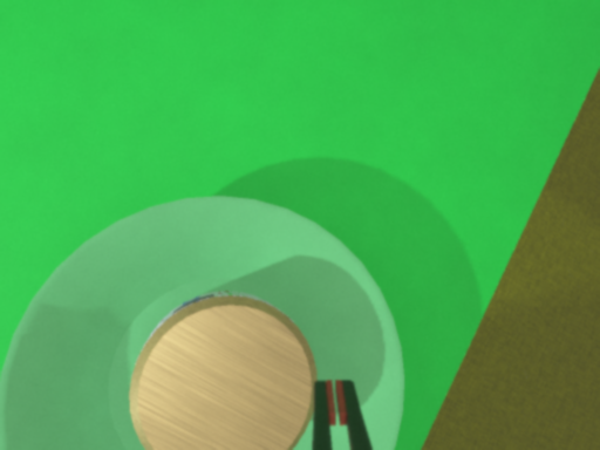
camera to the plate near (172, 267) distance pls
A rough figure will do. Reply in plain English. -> 23 centimeters or so.
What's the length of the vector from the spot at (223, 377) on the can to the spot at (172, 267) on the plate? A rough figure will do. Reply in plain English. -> That's roughly 6 centimeters.
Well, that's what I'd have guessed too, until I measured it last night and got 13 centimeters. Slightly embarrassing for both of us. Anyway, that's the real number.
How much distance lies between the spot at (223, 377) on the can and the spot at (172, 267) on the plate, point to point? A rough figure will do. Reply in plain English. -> It comes to 13 centimeters.
